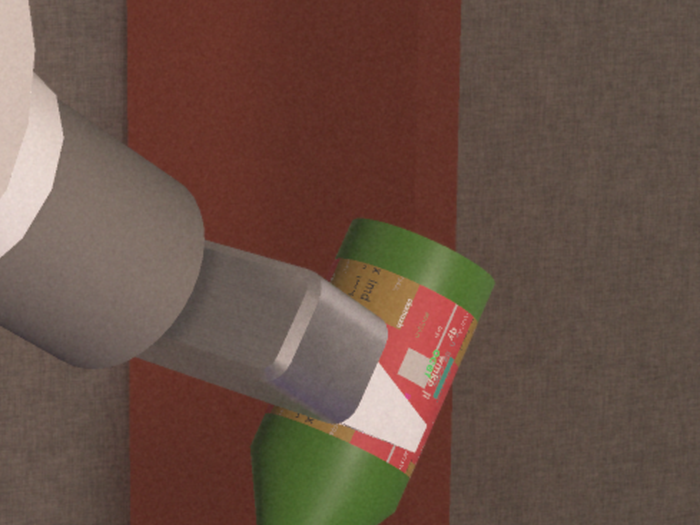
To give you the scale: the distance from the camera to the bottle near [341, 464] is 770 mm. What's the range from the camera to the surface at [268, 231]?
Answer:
roughly 3295 mm
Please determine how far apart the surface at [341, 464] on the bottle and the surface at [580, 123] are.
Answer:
roughly 3077 mm
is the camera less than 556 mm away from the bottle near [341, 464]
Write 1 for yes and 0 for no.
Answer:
0
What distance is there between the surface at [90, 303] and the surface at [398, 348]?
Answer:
roughly 144 mm
